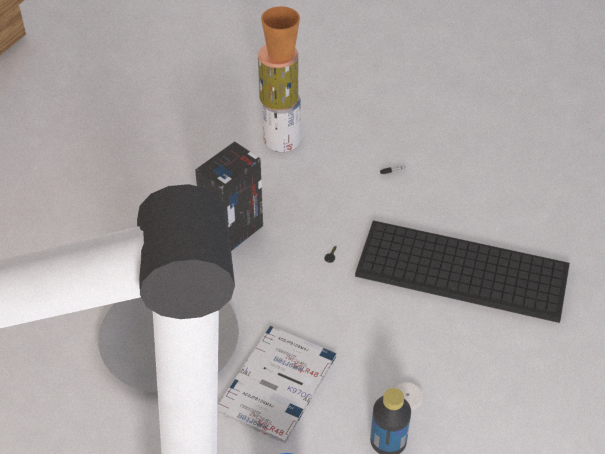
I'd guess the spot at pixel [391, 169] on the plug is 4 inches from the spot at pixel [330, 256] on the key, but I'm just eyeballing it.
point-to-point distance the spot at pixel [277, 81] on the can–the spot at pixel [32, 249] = 21 inches
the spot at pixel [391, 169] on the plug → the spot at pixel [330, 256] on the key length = 10 inches
